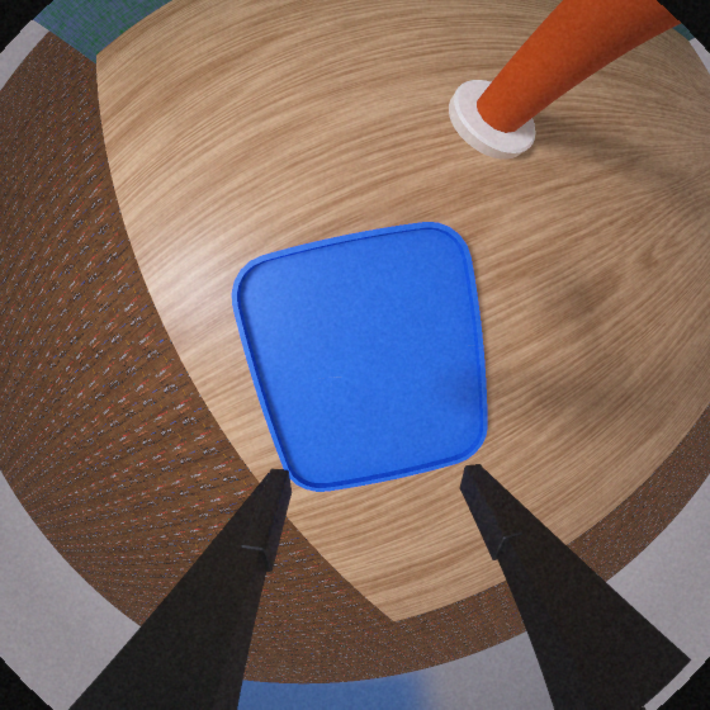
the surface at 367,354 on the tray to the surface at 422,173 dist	171 mm
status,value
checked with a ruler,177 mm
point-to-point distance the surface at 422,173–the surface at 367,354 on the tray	177 mm
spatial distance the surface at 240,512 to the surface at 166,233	270 mm
